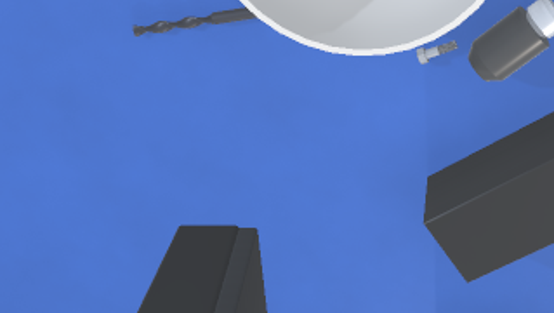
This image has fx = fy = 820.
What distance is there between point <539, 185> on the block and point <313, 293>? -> They're about 179 mm apart.
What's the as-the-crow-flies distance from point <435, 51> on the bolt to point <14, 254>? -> I get 306 mm.
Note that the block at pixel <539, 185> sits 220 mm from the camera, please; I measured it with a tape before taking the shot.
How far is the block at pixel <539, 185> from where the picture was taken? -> 220 mm from the camera.
